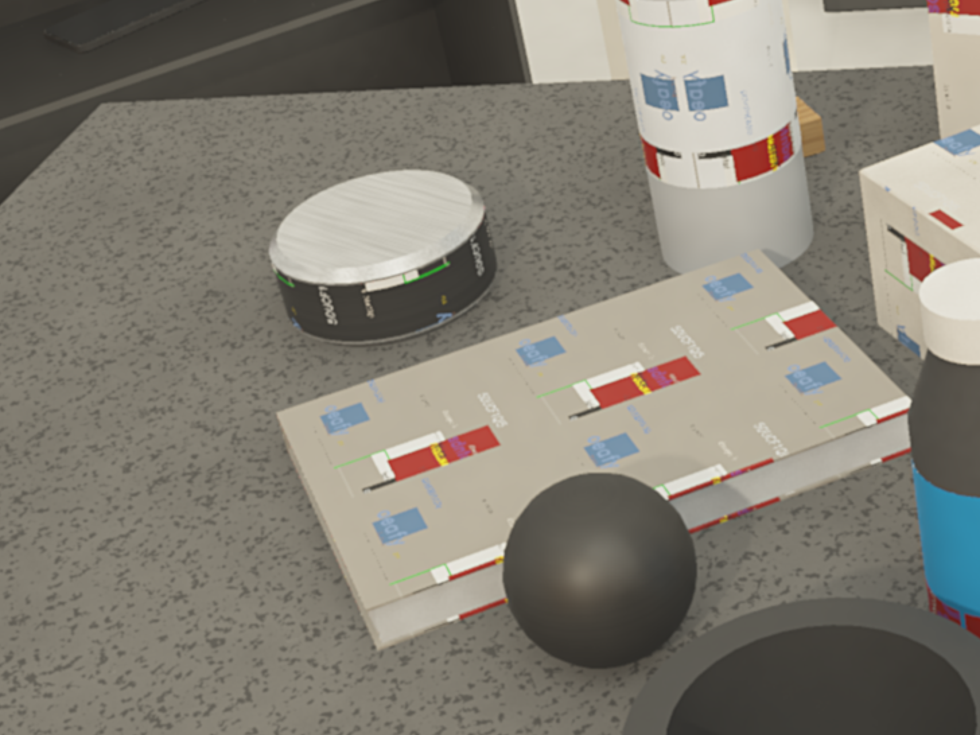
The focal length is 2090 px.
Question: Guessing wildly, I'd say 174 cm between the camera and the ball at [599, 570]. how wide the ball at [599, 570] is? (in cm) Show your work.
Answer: Distance from the camera ~ 59.4 cm
Edges: (502, 570), (696, 570)
Apparent span = 696 - 502 = 194 px
Real span = distance from the camera * apparent span / focal length = 59.4 * 194 / 2090 = 5.5 cm
